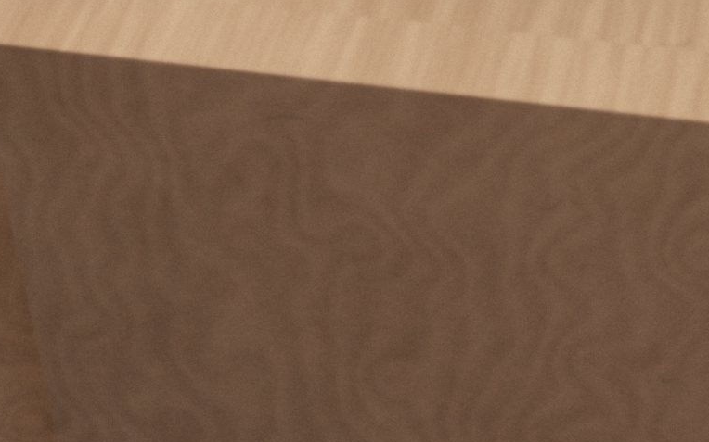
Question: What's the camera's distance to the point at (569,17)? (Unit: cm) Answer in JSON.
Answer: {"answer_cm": 26.4}

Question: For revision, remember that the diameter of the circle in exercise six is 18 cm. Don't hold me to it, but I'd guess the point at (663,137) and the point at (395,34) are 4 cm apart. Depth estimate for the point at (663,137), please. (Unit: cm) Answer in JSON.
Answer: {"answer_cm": 25}

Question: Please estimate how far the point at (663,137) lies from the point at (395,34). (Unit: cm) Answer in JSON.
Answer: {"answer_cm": 3.7}

